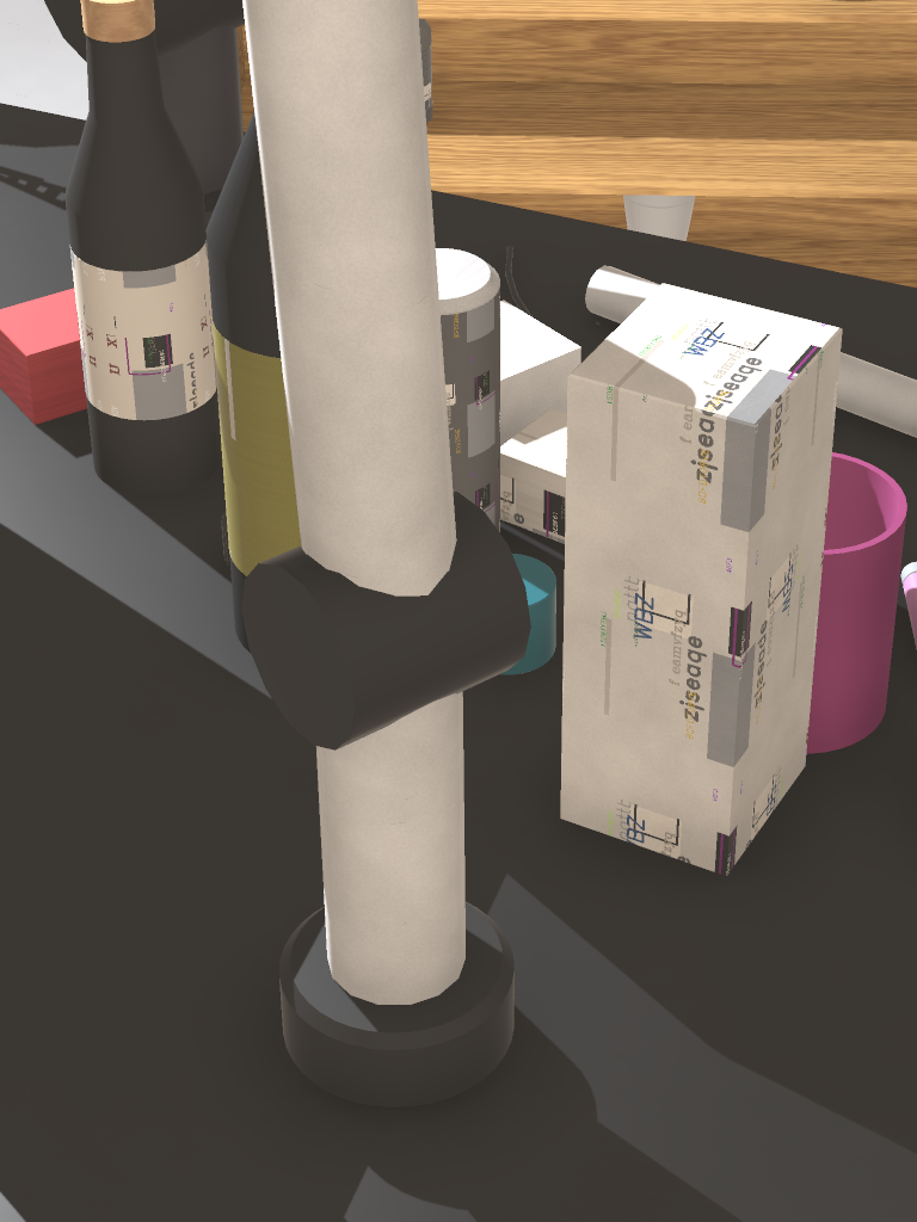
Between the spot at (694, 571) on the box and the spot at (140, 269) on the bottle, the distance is 0.338 meters.
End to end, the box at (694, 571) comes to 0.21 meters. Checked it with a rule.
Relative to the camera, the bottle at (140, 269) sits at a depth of 1.134 meters.
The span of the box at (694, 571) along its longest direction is 0.21 meters.
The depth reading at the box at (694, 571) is 0.917 meters.
